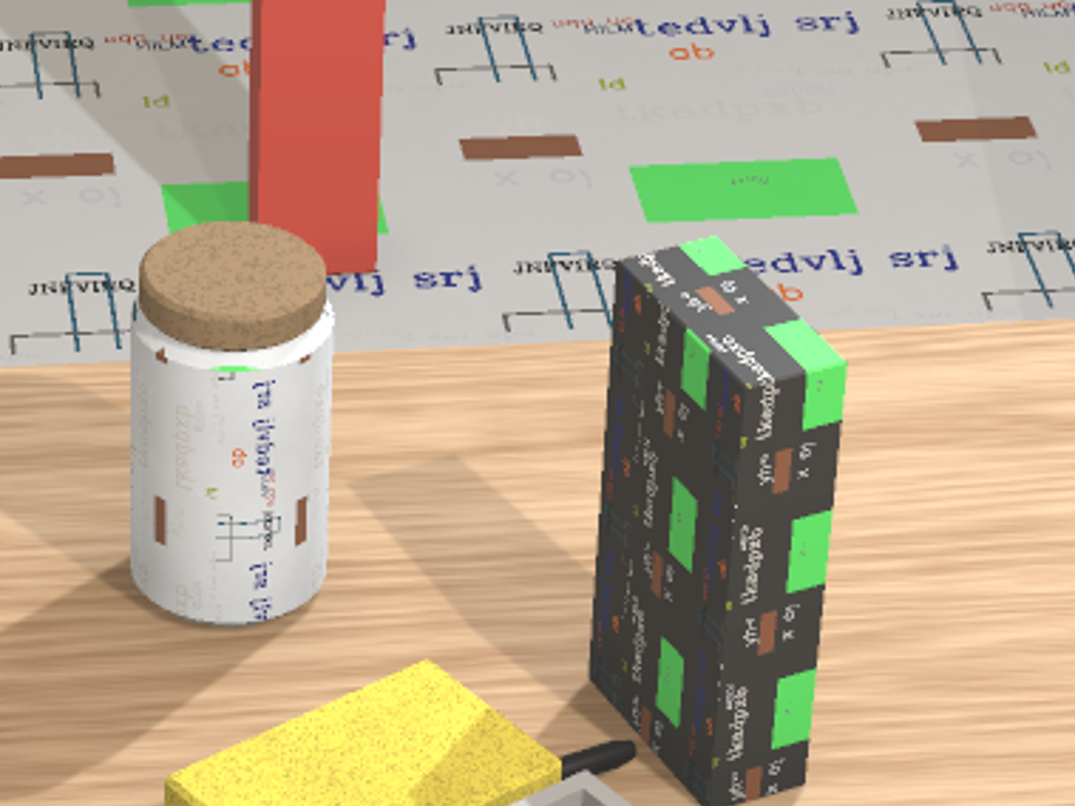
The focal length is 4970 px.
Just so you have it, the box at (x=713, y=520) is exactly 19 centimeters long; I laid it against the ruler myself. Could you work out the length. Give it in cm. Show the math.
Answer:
True size = 19.0 cm (as stated)
So the length is 19.0 cm.
